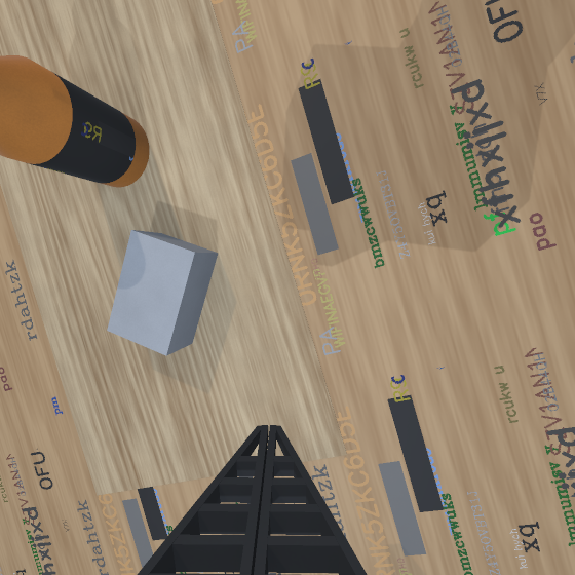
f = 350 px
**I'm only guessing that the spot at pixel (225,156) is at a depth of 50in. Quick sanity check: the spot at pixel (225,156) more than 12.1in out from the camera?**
No.

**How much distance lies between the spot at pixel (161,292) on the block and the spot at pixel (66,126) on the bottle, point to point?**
Somewhere around 4in.

